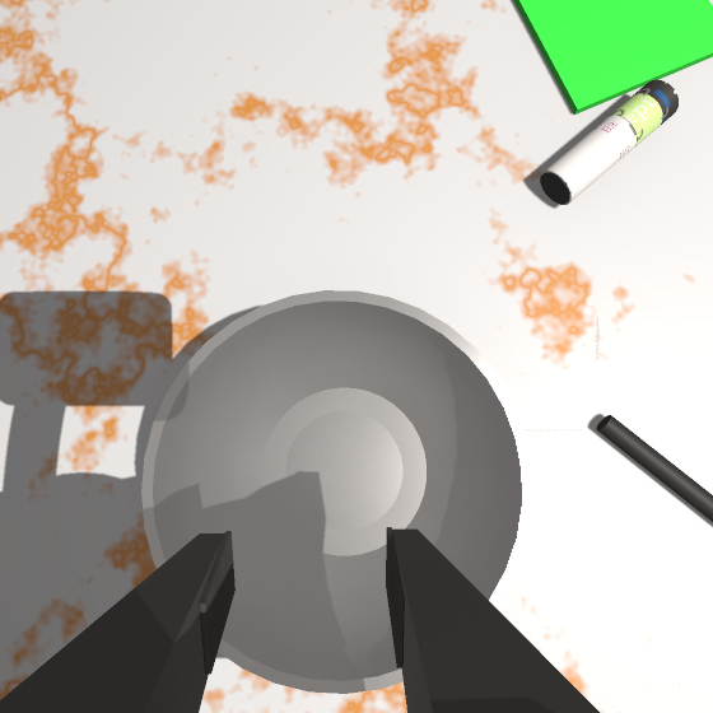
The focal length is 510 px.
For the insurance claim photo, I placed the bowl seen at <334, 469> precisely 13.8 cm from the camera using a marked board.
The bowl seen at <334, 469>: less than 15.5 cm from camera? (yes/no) yes
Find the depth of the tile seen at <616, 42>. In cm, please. 15.2 cm
